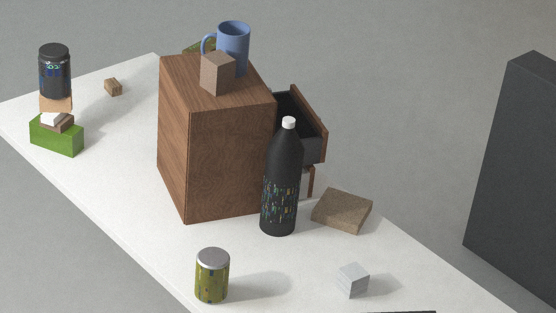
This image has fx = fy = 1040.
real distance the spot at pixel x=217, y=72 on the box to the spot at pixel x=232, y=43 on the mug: 0.1 metres
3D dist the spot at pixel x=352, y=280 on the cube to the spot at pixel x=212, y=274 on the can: 0.32 metres
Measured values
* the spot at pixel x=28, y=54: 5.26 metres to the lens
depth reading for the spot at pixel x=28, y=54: 5.26 metres
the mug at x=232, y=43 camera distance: 2.6 metres
